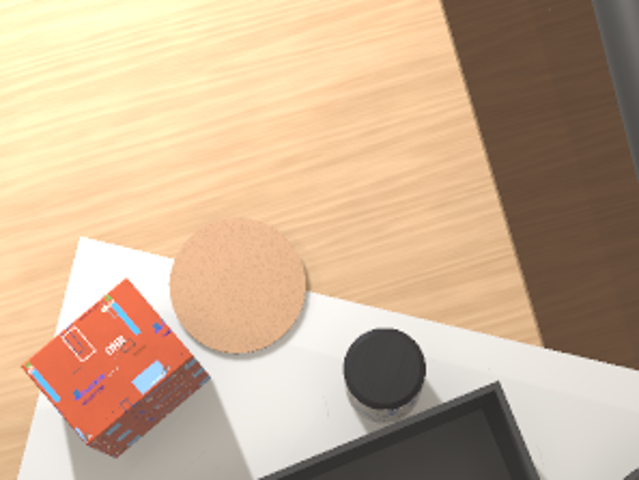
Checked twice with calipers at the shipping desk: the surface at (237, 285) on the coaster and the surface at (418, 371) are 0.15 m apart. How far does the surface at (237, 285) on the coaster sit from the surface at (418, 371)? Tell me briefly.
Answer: 0.15 m, as you mentioned.
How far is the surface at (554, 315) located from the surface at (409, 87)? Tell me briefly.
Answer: It comes to 0.69 m.
